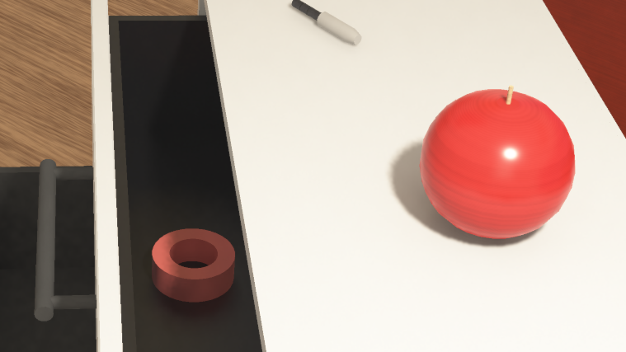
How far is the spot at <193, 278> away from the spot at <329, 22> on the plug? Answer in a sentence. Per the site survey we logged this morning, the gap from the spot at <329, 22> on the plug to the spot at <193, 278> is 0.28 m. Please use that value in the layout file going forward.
That's given as 0.28 m.
